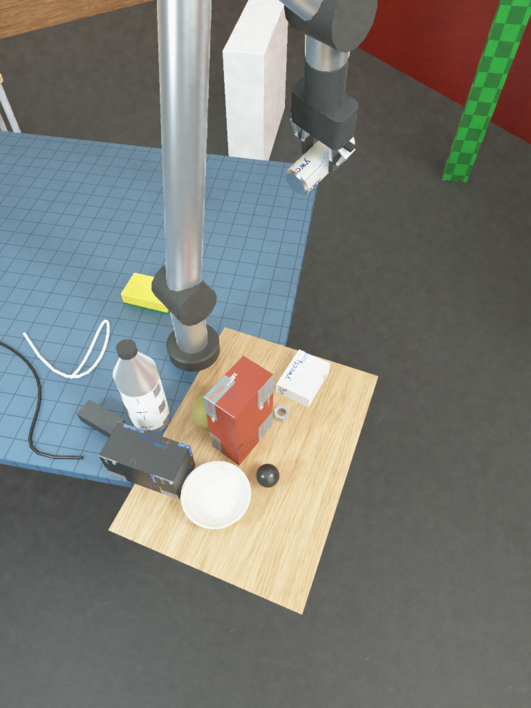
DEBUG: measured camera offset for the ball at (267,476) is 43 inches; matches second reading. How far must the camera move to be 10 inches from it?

It works out to 33 inches.

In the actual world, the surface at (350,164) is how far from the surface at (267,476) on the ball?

Straight line: 102.8 inches.

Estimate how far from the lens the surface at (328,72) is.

The camera is 35.8 inches from the surface at (328,72).

